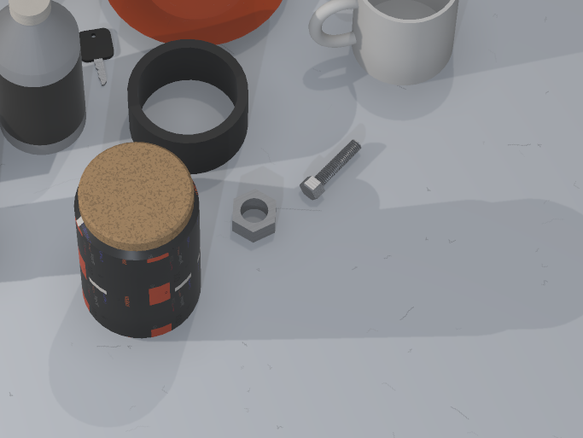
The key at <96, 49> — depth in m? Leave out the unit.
2.3
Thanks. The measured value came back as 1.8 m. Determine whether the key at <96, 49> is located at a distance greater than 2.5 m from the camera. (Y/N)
N
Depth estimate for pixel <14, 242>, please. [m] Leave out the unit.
1.7
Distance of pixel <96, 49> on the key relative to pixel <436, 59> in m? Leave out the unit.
0.2
